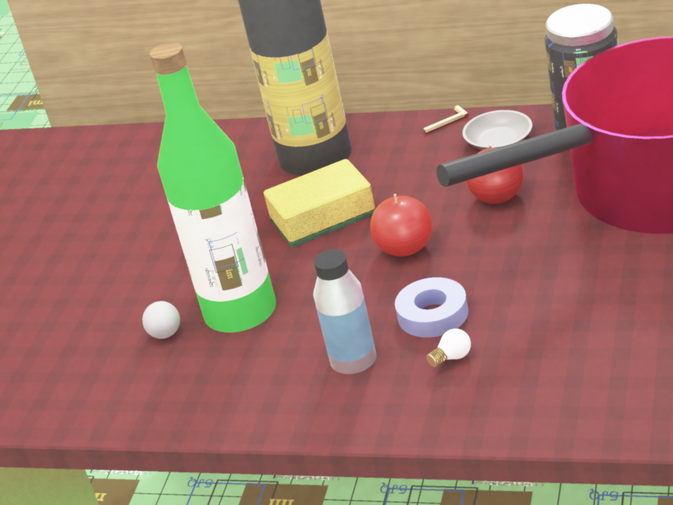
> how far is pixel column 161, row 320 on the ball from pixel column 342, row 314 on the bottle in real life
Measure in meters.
It comes to 0.22 m.
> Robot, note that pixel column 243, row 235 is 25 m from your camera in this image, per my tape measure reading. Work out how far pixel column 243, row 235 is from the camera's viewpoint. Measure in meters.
Roughly 1.42 m. The 25 m figure must have the wrong number or unit.
